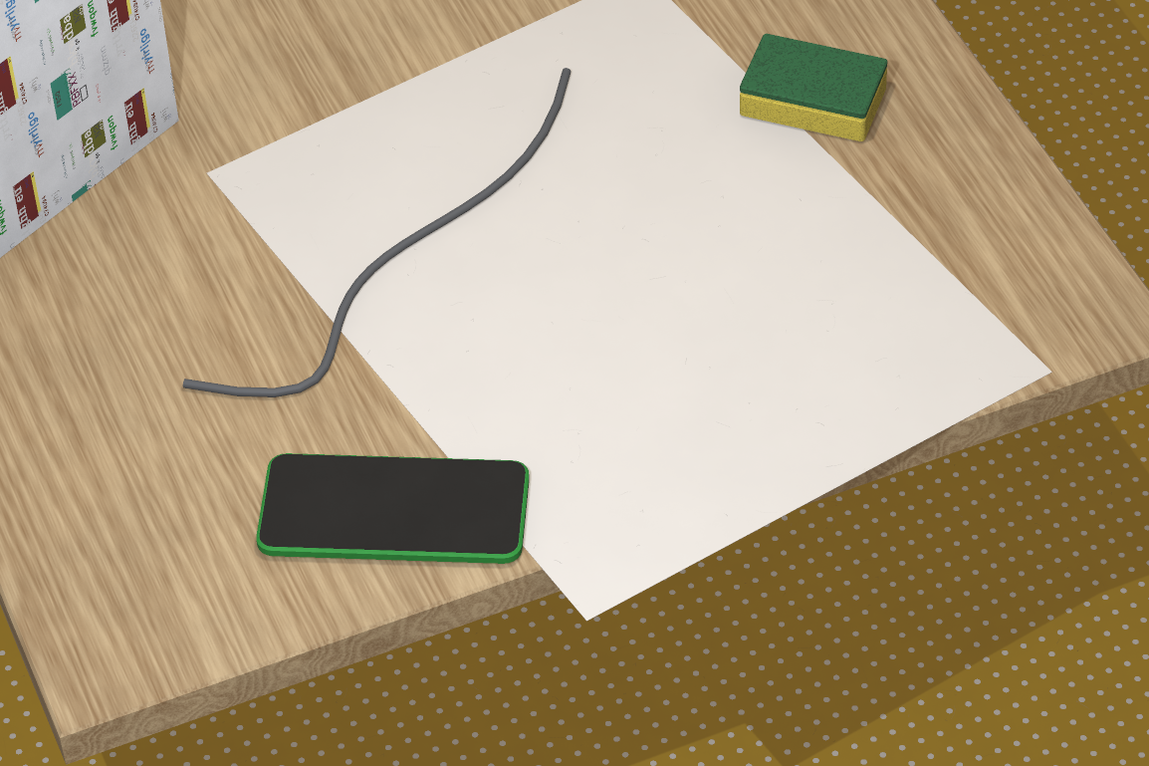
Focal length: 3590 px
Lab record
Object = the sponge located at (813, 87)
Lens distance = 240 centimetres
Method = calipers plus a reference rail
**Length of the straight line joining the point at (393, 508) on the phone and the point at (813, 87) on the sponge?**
~44 centimetres.

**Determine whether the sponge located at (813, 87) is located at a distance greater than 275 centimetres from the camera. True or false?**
False.

